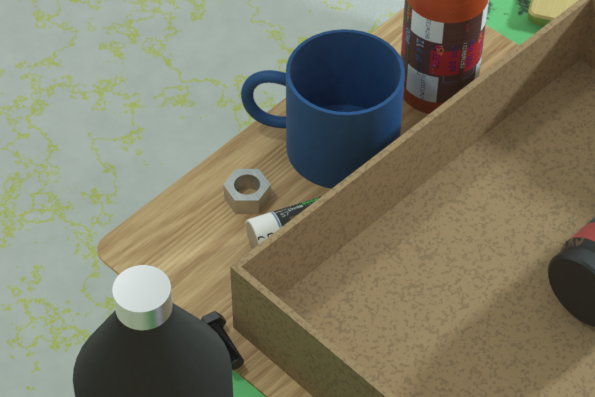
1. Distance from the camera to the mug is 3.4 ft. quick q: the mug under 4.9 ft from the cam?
yes
